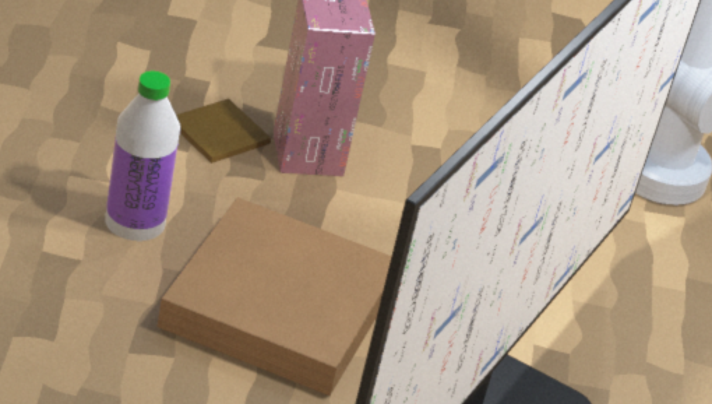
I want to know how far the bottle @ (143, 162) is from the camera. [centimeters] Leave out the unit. 188
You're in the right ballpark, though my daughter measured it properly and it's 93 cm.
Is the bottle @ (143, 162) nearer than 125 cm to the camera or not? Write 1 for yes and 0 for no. 1
